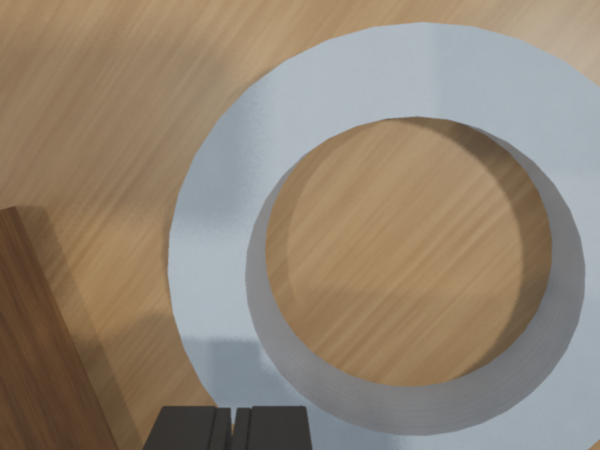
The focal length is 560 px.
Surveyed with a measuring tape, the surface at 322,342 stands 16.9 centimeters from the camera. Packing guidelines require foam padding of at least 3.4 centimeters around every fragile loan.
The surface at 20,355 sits 15.7 centimeters from the camera.
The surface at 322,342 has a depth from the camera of 16.9 centimeters.
